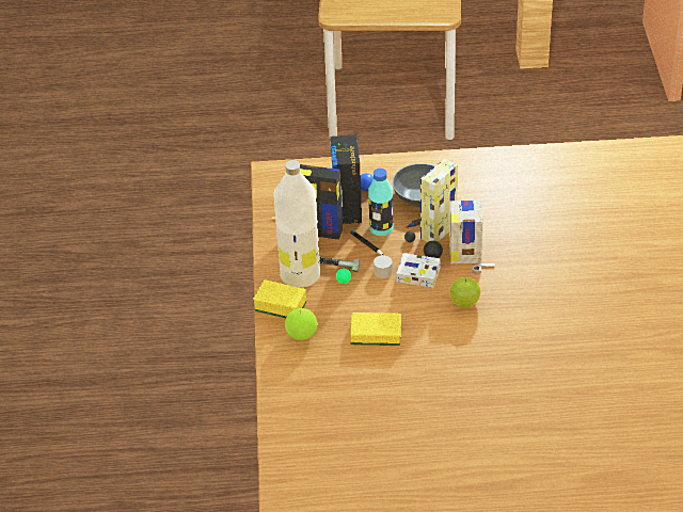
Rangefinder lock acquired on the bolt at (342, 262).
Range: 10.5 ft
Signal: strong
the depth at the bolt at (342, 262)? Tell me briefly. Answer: Based on your figure, 10.5 ft.
